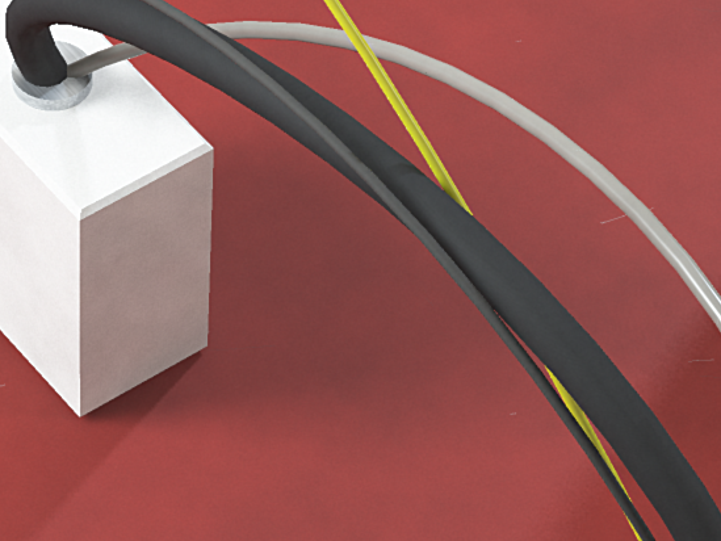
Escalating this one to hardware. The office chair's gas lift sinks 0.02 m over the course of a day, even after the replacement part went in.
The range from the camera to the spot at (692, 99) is 1.528 m.
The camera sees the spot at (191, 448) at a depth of 1.421 m.
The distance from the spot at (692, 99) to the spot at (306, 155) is 0.135 m.
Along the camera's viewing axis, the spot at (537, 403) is 1.439 m out.
